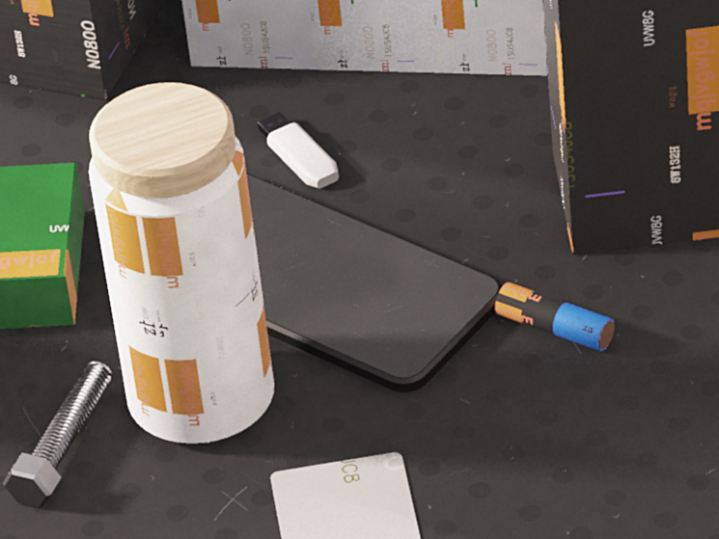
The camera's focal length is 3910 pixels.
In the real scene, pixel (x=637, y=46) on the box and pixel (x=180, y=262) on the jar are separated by 0.2 meters, point to point.
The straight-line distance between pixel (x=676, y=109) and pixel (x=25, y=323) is 0.3 meters.
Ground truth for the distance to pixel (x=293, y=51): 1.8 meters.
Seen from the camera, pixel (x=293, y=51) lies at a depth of 1.8 meters.
